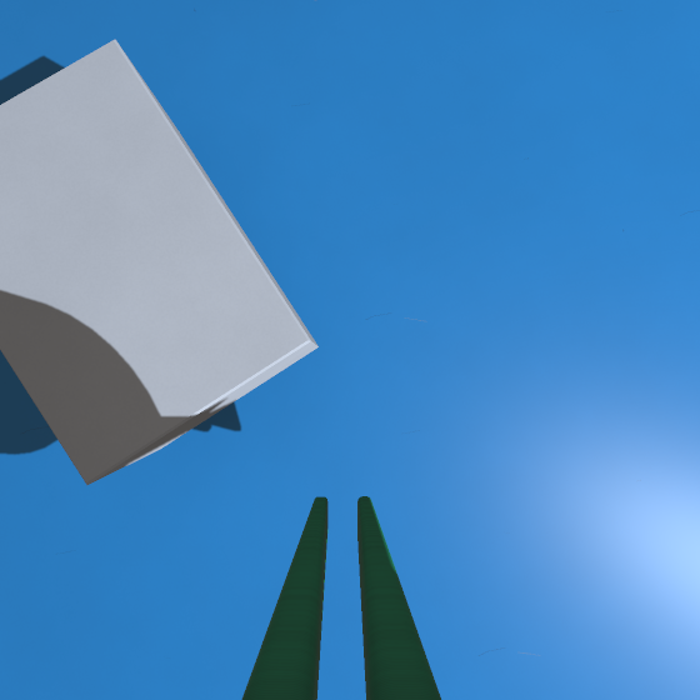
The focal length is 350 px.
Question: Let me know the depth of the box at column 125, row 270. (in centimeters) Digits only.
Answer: 10.9

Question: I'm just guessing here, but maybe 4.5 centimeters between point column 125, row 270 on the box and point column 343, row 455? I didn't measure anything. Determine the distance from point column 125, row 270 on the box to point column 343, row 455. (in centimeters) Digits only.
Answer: 10.9

